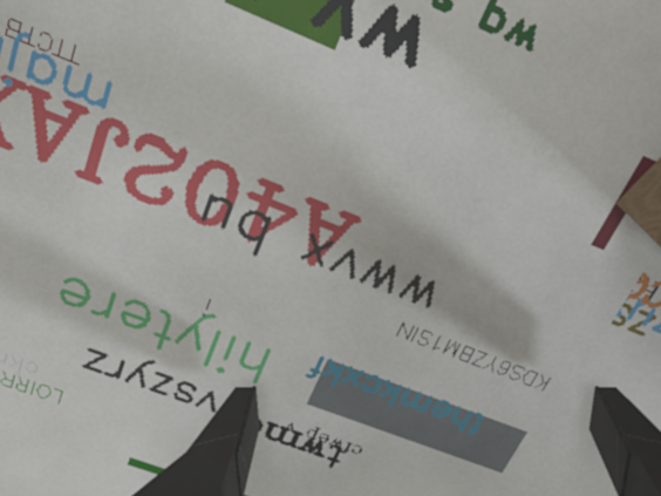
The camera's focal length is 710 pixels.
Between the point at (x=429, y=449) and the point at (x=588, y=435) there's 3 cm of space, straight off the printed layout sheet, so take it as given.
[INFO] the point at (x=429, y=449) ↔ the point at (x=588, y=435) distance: 3 cm
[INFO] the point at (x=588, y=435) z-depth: 13 cm
